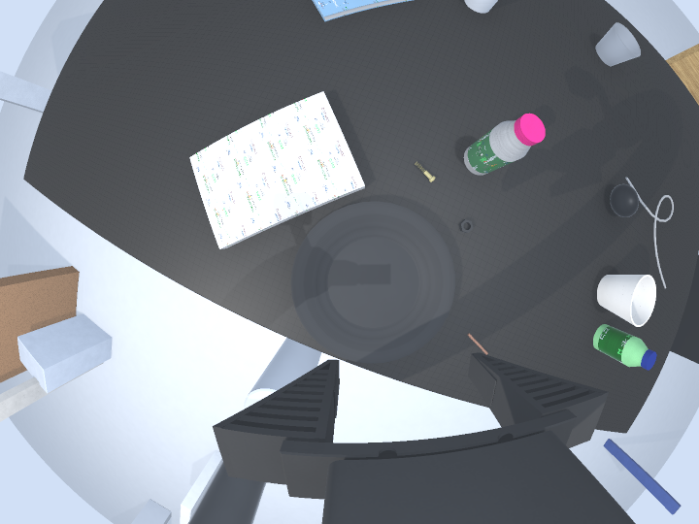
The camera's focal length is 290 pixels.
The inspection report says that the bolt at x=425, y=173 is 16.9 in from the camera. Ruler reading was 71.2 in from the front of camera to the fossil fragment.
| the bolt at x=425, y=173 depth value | 16.9 in |
